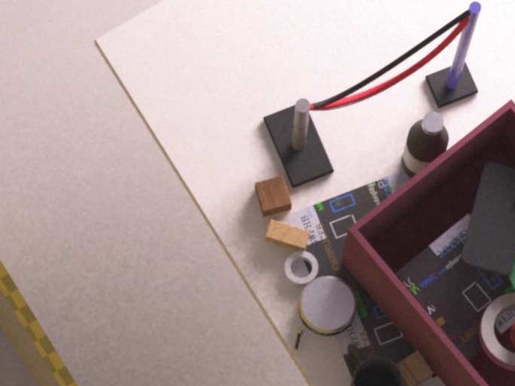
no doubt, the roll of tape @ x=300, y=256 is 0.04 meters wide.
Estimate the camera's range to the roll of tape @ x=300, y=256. 3.26 meters
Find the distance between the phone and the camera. 3.16 meters
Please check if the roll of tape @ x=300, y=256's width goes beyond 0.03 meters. Yes
